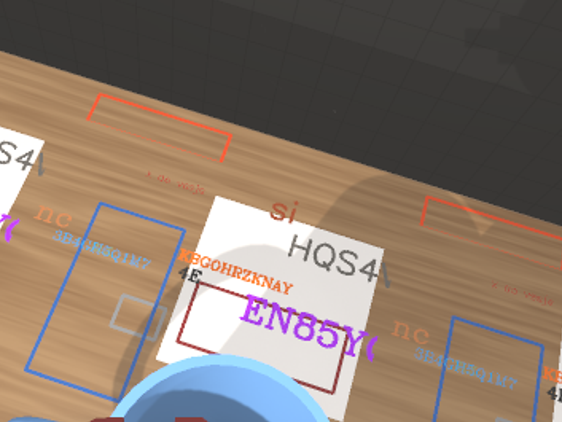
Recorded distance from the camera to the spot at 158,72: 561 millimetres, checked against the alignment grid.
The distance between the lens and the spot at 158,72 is 561 millimetres.
